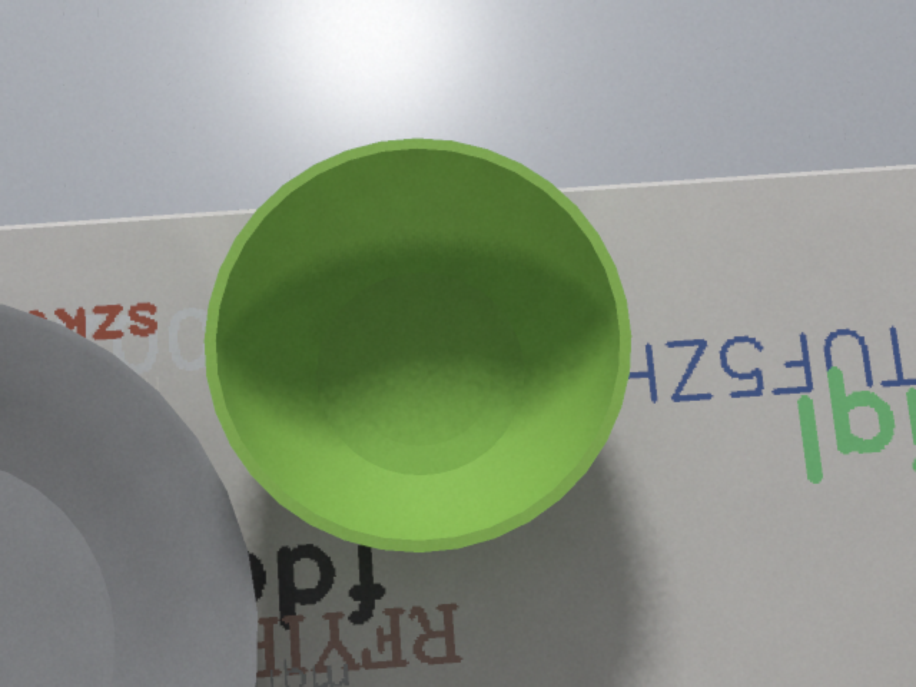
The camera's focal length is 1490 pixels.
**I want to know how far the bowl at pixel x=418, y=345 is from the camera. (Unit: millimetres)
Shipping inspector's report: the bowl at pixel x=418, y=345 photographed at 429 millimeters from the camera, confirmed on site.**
429

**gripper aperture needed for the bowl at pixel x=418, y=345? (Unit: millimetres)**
110

